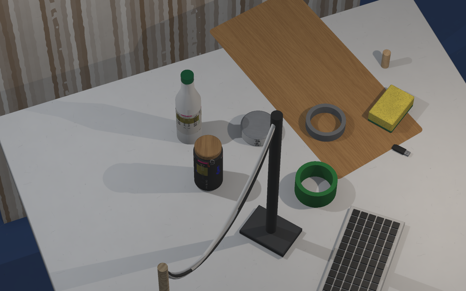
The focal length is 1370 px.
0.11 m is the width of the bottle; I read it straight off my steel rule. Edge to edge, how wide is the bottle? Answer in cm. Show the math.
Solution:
Real size ~ 11.0 cm, as given
So the width is 11.0 cm.
